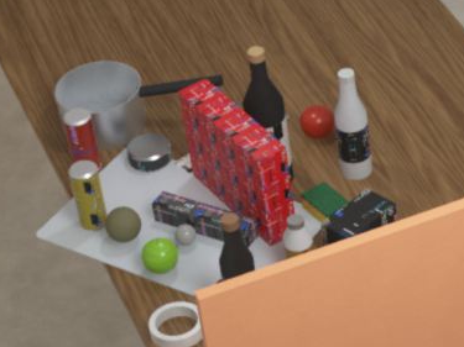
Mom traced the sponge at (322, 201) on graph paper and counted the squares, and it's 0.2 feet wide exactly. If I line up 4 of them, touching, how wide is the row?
0.8 feet
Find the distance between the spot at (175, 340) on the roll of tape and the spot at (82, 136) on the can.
approx. 1.7 feet
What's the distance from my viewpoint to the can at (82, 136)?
approx. 12.4 feet
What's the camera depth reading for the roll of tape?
approx. 11.3 feet
